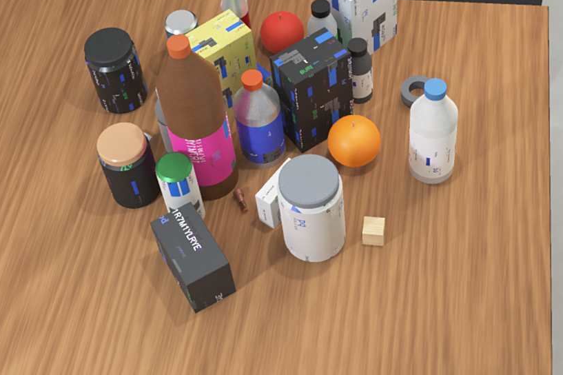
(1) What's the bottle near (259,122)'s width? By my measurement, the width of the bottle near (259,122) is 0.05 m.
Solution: 0.05 m
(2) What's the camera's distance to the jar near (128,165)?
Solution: 1.09 m
